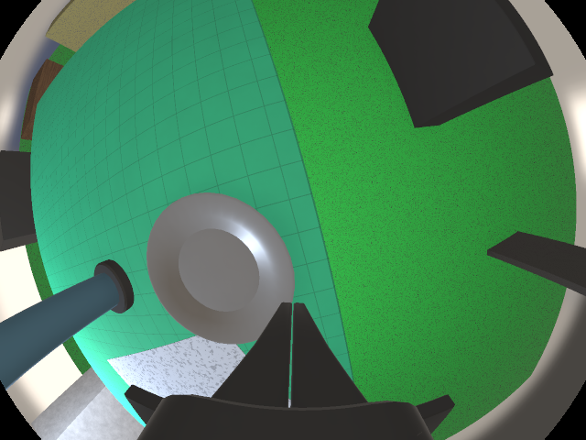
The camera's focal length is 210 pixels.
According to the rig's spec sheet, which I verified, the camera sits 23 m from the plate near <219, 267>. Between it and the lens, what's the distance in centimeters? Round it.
Roughly 23 cm. The 23 m figure must have the wrong number or unit.
